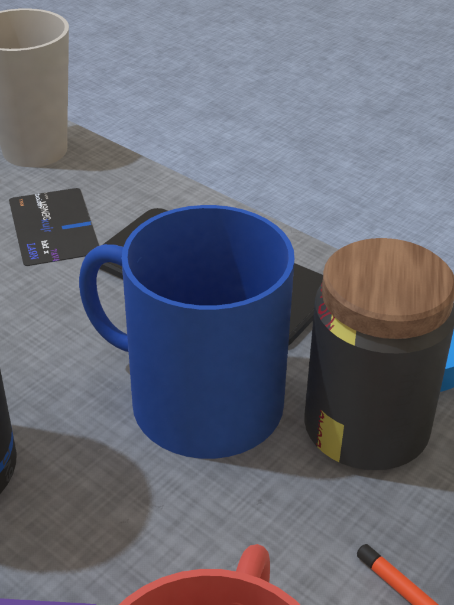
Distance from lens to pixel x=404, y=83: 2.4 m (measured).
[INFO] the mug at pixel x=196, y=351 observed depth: 0.49 m.
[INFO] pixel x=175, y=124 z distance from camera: 2.23 m.
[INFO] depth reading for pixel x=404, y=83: 2.4 m.
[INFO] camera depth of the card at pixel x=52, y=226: 0.71 m.
